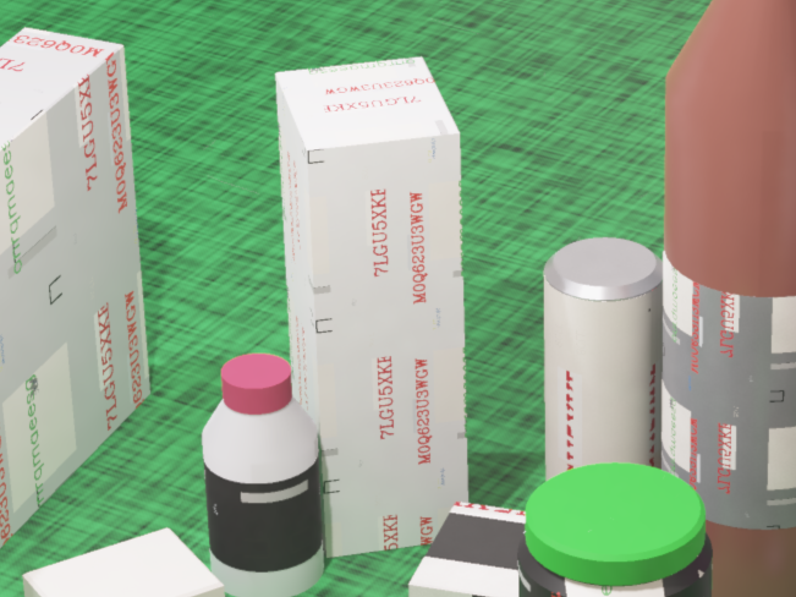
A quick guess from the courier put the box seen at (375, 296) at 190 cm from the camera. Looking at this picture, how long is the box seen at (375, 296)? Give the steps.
Distance from the camera ≈ 157.7 cm
Edge pixels: (365, 64), (390, 549)
Apparent size = √((390 − 365)² + (549 − 64)²) = 486 px
Focal length ≈ 3570 px
True size = distance from the camera × apparent size ÷ focal length = 157.7 × 486 ÷ 3570 = 21.5 cm
